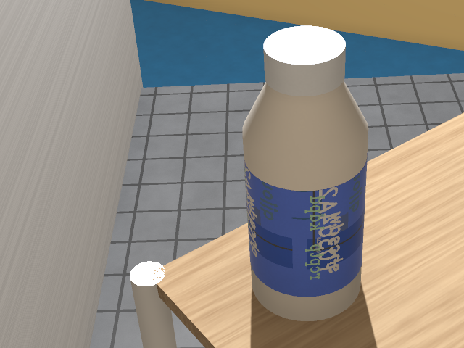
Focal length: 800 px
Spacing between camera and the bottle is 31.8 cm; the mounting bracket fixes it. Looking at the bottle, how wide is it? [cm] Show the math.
Depth = 31.8 cm (as stated)
Endpoints: (244, 173), (366, 173)
Size in pixels = 366 - 244 = 122 px
Actual size = depth * size in pixels / focal length = 31.8 * 122 / 800 = 4.8 cm
